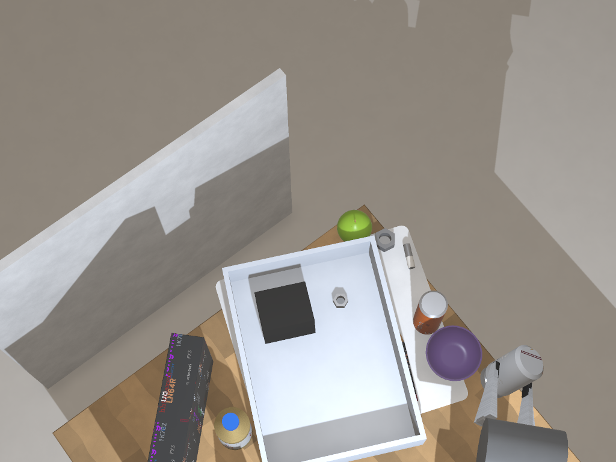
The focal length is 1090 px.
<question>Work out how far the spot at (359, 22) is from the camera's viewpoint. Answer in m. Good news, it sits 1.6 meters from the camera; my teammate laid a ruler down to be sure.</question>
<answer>1.6 meters</answer>
